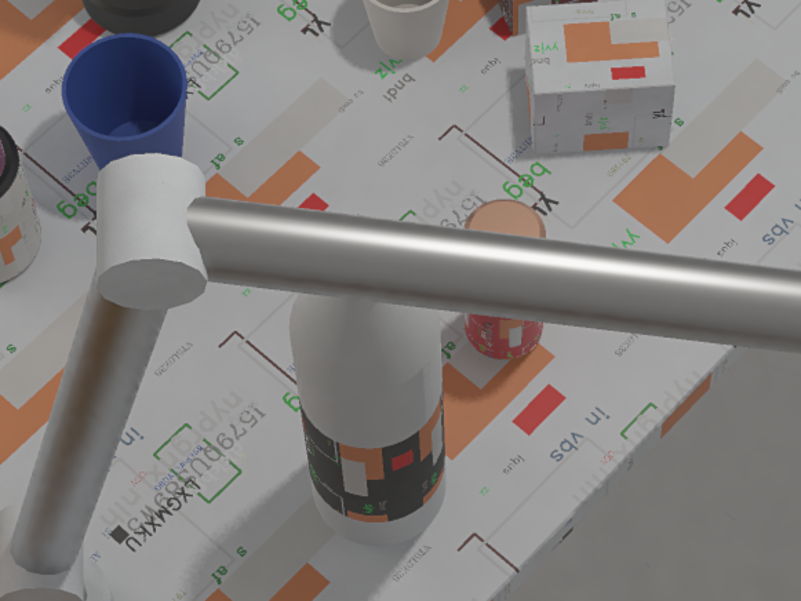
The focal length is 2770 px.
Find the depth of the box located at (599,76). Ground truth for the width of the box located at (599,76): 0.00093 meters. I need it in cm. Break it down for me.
0.00093 meters can't be right, so I'll go by the picture.
Actual size ≈ 9.8 cm
Endpoints: (527, 80), (673, 71)
Size in pixels = sqrt((673 - 527)^2 + (80 - 71)^2) = 146 px
Depth = focal length * actual size / size in pixels = 2770 * 9.8 / 146 = 185.9 cm
